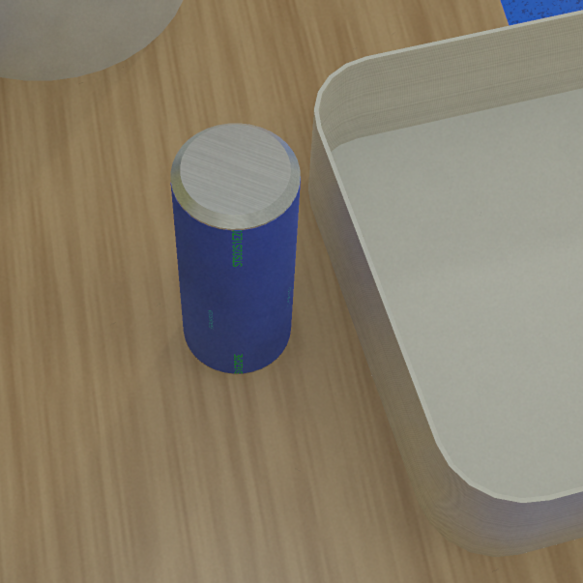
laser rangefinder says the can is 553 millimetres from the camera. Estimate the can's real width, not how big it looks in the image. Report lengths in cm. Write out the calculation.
Distance = 55.3 cm (from the question)
Edge pixels: (176, 248), (295, 248)
Size in the image = 295 − 176 = 119 px
Focal length ≈ 1300 px
Actual size = distance × size in the image / focal length = 55.3 × 119 / 1300 = 5.1 cm
